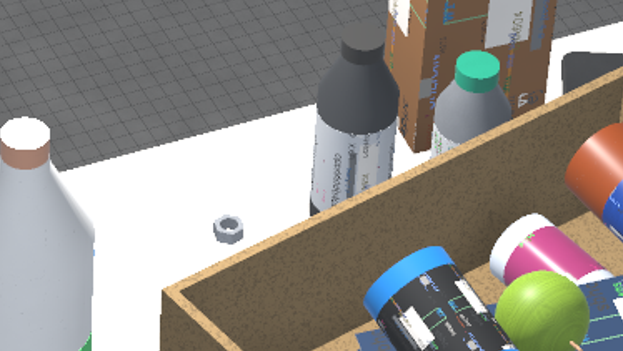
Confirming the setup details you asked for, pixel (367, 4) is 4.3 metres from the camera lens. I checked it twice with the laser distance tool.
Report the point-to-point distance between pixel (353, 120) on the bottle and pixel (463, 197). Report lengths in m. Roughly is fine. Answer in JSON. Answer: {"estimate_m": 0.1}
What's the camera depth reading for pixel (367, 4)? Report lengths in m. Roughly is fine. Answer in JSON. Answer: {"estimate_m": 4.3}
